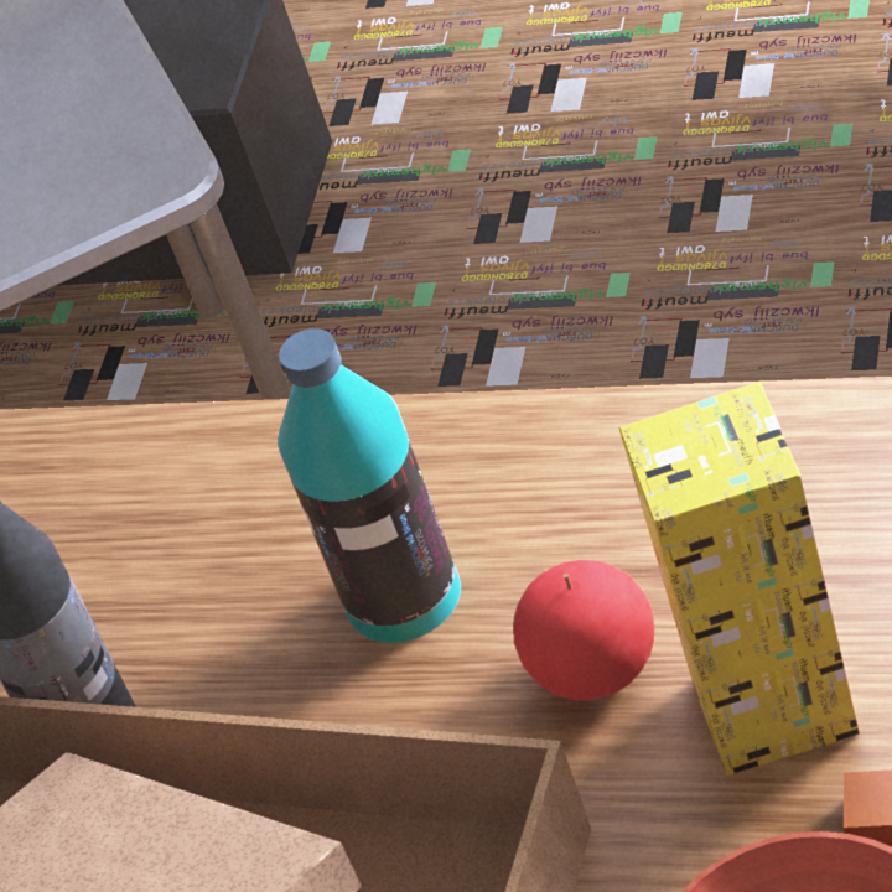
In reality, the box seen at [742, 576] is 7 cm wide.
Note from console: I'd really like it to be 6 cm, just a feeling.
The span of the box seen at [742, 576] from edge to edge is 7 cm.
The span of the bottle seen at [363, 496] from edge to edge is 7 cm.
